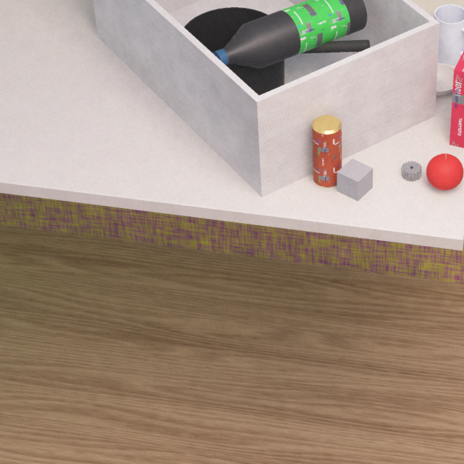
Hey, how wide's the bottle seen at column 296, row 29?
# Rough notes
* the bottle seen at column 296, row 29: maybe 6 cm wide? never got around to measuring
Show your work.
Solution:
Depth ~ 284.9 cm
Opposite edges: (281, 10), (298, 54)
Apparent size = sqrt((298 - 281)**2 + (54 - 10)**2) = 47 px
Focal length ~ 1530 px
Real size = depth * apparent size / focal length = 284.9 * 47 / 1530 = 8.8 cm
